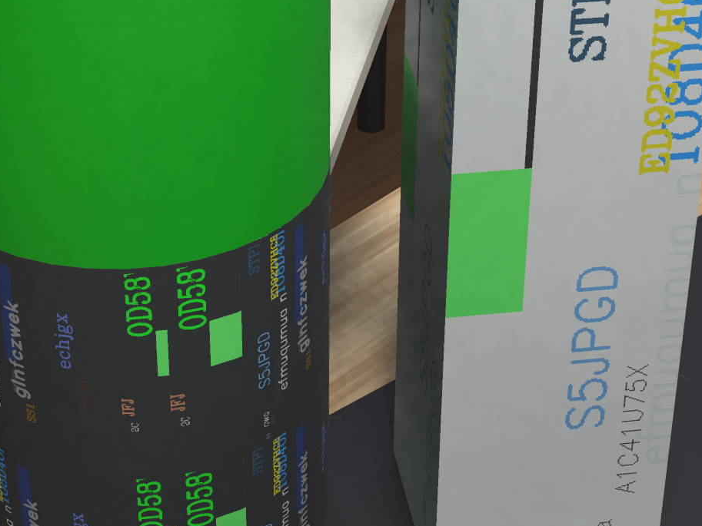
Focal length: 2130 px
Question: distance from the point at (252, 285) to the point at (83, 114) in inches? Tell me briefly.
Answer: Going straight from the point at (252, 285) to the point at (83, 114) covers 2.2 inches.

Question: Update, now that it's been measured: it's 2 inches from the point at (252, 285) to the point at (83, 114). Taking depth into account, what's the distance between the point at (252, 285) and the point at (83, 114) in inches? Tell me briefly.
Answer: As the crow flies, the point at (252, 285) to the point at (83, 114) is 2 inches.

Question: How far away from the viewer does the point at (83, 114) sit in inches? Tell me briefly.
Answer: Seen from the camera, the point at (83, 114) lies at a depth of 14.3 inches.

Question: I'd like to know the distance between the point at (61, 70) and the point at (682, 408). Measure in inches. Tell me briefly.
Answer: The 3D distance between the point at (61, 70) and the point at (682, 408) comes to 10.5 inches.

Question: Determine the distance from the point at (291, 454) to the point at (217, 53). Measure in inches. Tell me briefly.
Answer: A string stretched from the point at (291, 454) to the point at (217, 53) would measure 3.8 inches.

